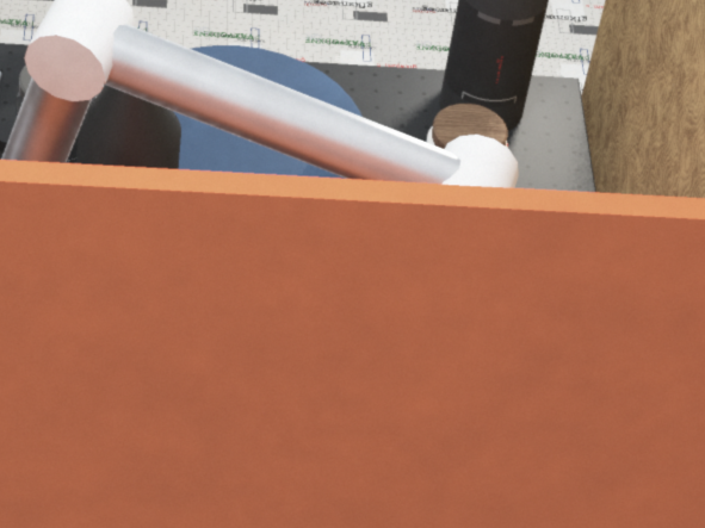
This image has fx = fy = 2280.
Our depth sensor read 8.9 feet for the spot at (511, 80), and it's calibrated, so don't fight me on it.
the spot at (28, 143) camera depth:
6.9 feet
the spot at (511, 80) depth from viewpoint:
8.9 feet
